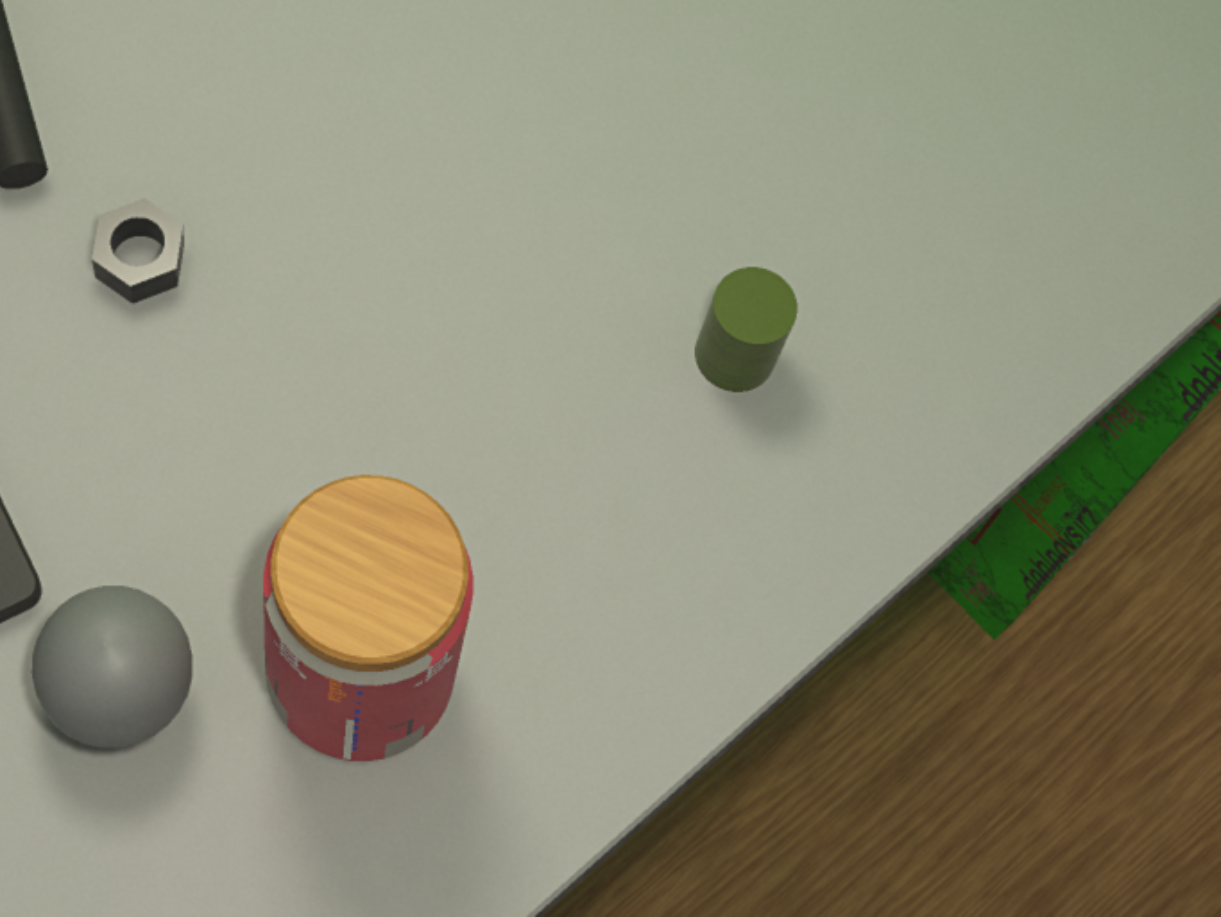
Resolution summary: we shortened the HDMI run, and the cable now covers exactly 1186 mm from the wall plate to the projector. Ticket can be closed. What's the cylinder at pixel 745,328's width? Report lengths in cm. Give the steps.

Depth ≈ 109.9 cm
Edges: (708, 314), (782, 344)
Size in the image = √((782 − 708)² + (344 − 314)²) = 80 px
Focal length ≈ 2540 px
True size = depth × size in the image / focal length = 109.9 × 80 / 2540 = 3.5 cm
